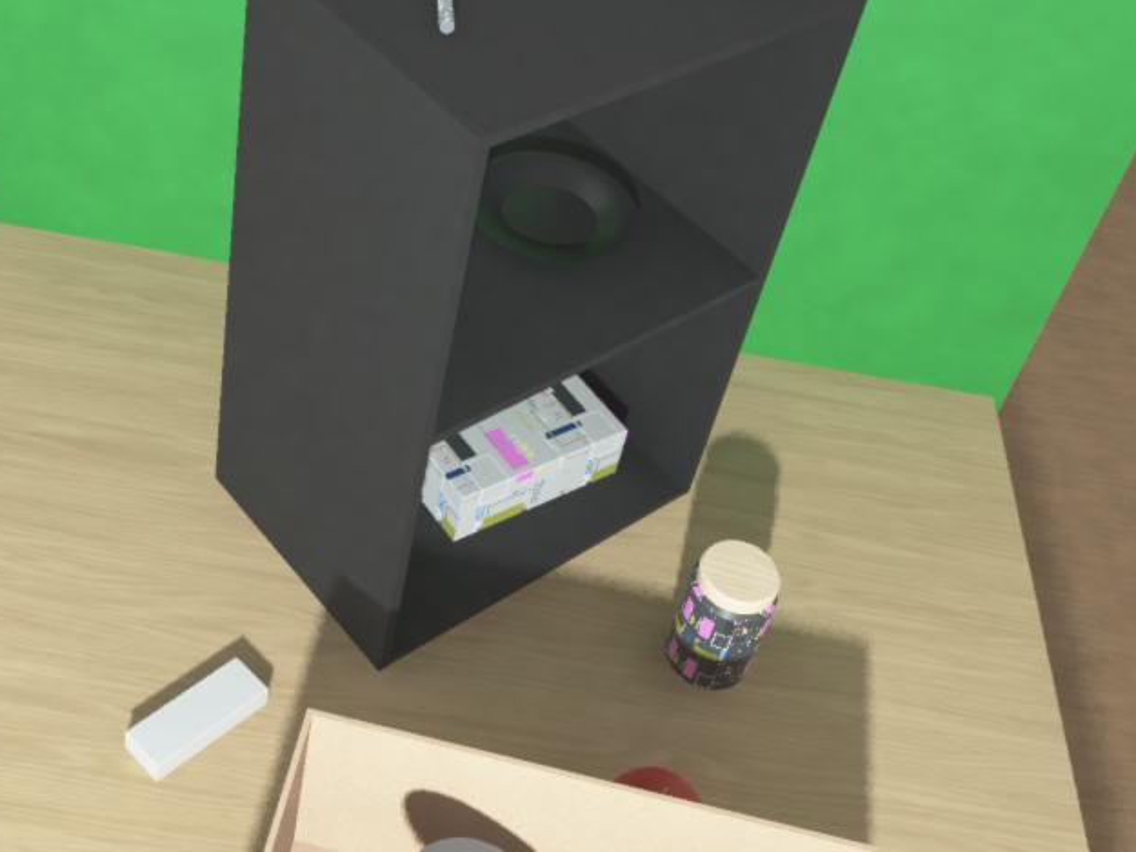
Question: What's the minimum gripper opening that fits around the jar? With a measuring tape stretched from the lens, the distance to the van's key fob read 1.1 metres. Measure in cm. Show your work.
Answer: Distance ≈ 132.9 cm
Endpoints: (683, 599), (764, 631)
Apparent size = √((764 − 683)² + (631 − 599)²) = 87 px
Focal length ≈ 1620 px
True size = distance × apparent size / focal length = 132.9 × 87 / 1620 = 7.1 cm
